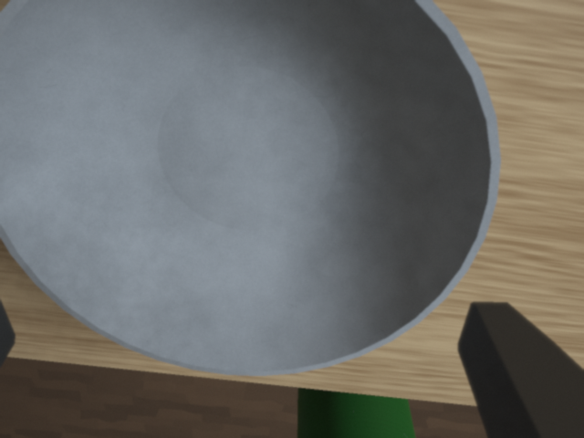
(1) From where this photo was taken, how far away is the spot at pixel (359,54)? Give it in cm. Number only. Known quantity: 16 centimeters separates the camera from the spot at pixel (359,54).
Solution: 16
